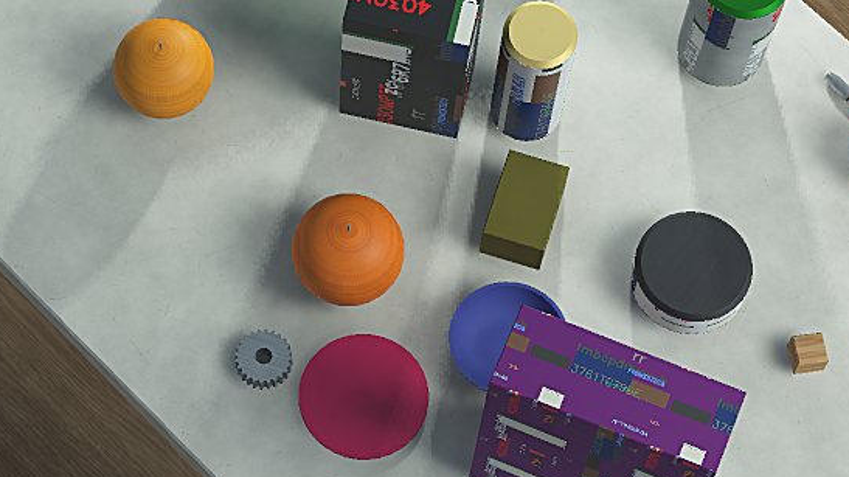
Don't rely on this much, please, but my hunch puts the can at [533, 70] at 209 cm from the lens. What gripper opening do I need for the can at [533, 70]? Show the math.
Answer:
Depth ≈ 186.7 cm
Edge pixels: (497, 64), (569, 78)
Span in the image = √((569 − 497)² + (78 − 64)²) = 73 px
Focal length ≈ 2630 px
Actual span = depth × span in the image / focal length = 186.7 × 73 / 2630 = 5.2 cm
